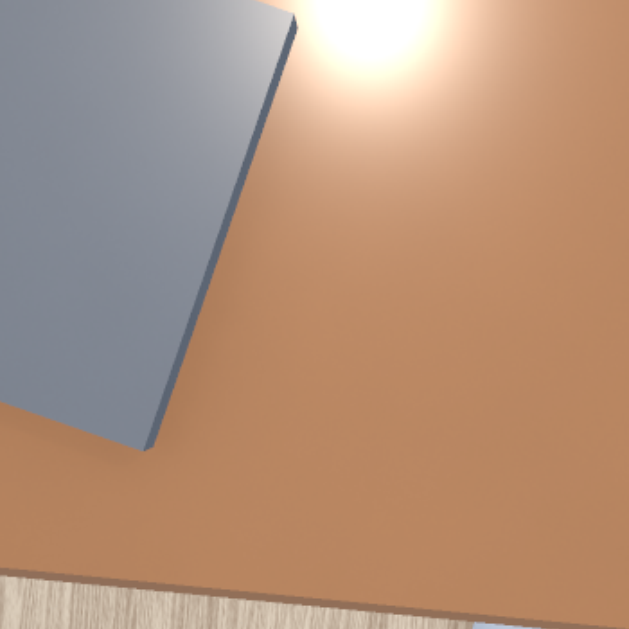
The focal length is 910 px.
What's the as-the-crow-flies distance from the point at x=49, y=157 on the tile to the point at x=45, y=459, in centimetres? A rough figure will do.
5 centimeters.

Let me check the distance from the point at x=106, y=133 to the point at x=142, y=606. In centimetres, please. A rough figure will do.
104 centimeters.

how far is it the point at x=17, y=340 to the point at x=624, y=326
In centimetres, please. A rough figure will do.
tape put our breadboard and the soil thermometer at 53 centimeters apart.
10 centimeters.

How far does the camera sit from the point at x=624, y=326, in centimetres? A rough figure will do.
15 centimeters.

